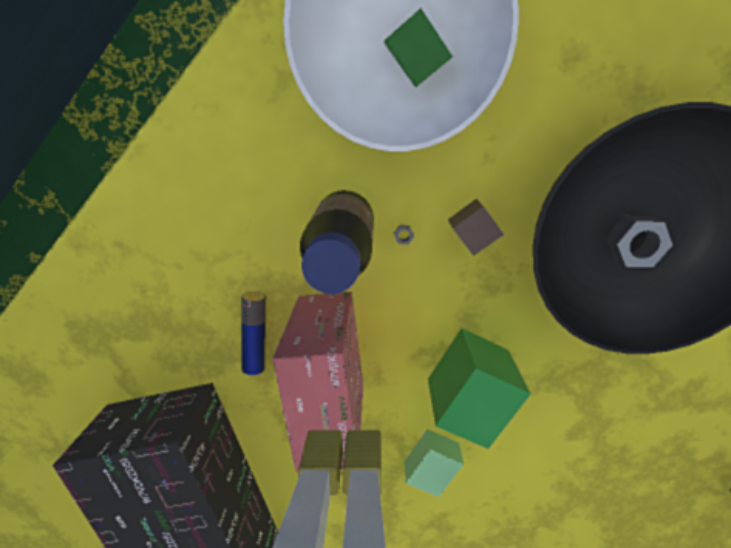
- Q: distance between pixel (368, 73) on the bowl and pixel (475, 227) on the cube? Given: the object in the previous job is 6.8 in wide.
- 4.8 in
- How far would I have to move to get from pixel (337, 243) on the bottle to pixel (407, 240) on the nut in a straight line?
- 4.2 in
